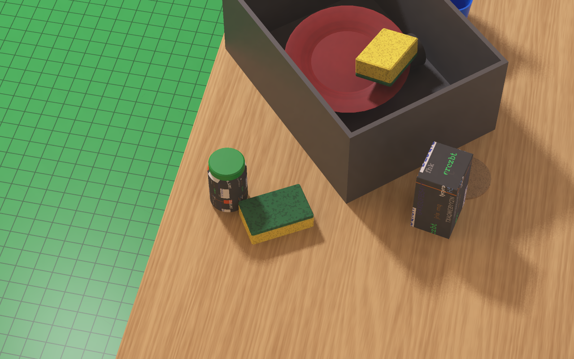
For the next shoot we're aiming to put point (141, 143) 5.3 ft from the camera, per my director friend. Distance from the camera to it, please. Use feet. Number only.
10.6
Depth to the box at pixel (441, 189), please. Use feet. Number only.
6.3
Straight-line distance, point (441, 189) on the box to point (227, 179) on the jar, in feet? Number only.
1.1
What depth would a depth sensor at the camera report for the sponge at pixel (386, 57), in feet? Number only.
6.8
